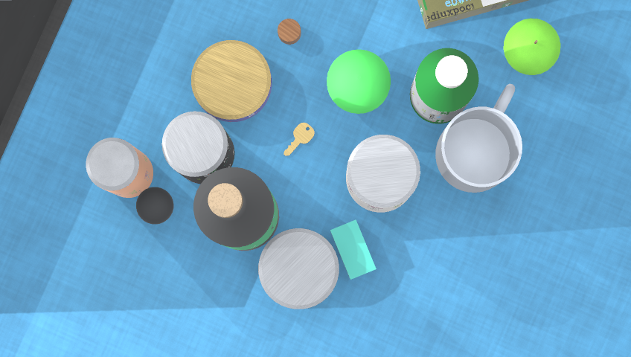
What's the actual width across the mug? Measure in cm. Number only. 10
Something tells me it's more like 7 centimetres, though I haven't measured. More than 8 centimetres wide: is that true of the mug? yes
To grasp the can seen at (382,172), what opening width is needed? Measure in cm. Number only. 7
